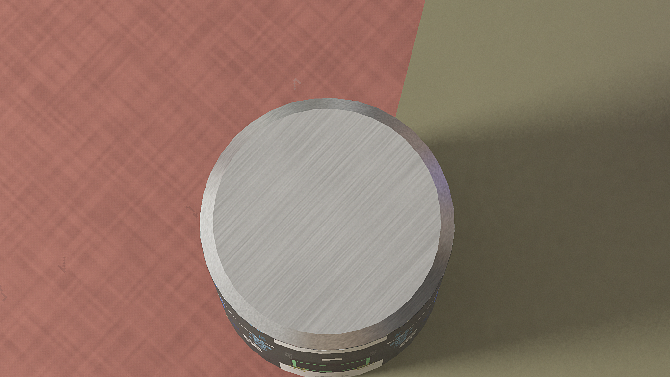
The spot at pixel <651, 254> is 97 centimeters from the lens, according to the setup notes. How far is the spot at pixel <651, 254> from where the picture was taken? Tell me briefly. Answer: The depth is 97 centimeters.
